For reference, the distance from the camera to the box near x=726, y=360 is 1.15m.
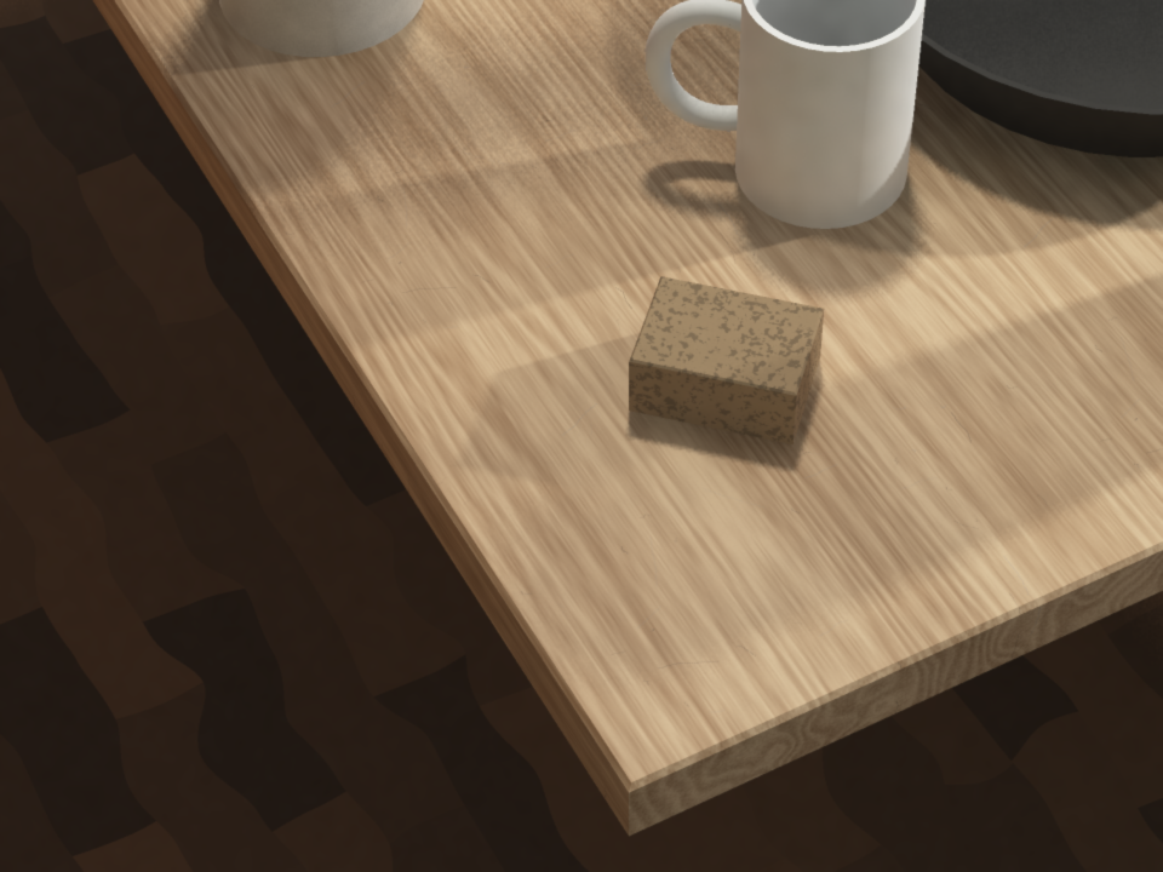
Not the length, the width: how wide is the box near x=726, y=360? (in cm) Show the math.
Depth = 115.0 cm (your figure)
Endpoints: (637, 341), (814, 377)
Apparent span = √((814 − 637)² + (377 − 341)²) = 181 px
Focal length ≈ 2790 px
Physical span = depth × apparent span ÷ focal length = 115.0 × 181 ÷ 2790 = 7.5 cm
